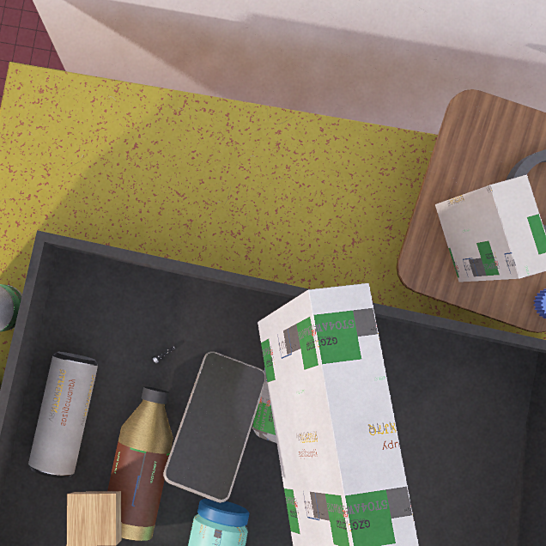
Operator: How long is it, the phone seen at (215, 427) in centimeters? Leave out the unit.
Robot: 14.6
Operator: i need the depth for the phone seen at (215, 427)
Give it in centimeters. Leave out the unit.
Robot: 94.3
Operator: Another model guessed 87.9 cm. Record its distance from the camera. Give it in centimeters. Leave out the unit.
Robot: 94.3
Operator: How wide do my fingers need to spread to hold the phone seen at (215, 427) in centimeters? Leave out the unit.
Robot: 7.1
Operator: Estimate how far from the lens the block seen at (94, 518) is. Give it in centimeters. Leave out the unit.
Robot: 93.5
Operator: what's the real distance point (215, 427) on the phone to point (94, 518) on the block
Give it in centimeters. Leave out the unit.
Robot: 15.8
